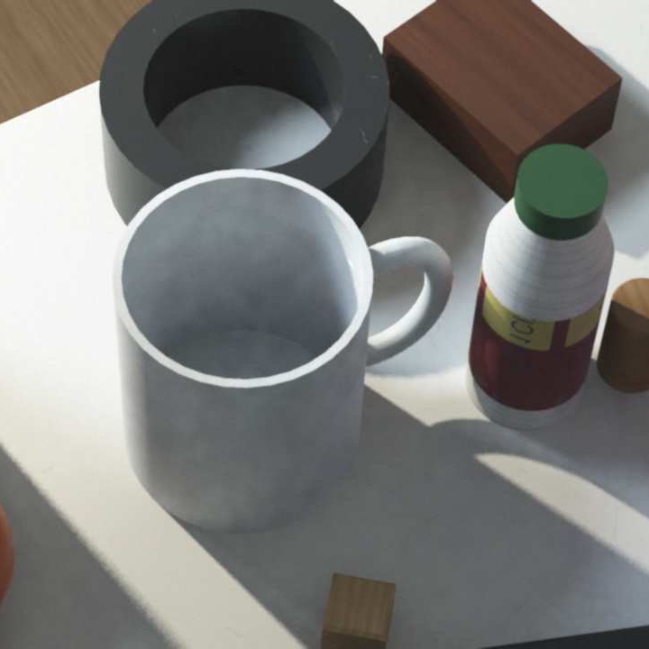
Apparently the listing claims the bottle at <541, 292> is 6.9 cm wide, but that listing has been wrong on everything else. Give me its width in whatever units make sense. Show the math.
Depth ~ 84.8 cm
Endpoints: (479, 277), (604, 297)
Apparent size = sqrt((604 - 479)**2 + (297 - 277)**2) = 127 px
Focal length ~ 2470 px
Physical size = depth * apparent size / focal length = 84.8 * 127 / 2470 = 4.4 cm
